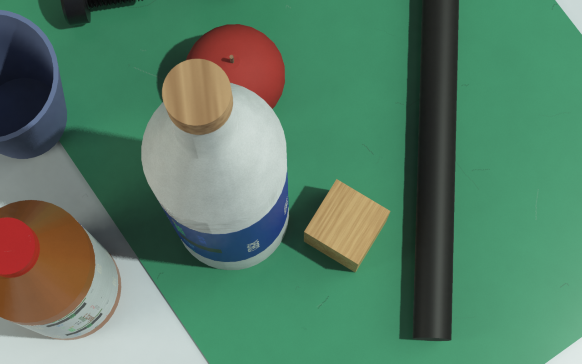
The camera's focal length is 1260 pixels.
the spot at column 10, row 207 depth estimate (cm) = 70.8
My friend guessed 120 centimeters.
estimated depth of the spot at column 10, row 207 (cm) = 70.8
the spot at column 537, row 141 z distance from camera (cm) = 85
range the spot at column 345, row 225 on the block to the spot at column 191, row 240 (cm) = 11.2
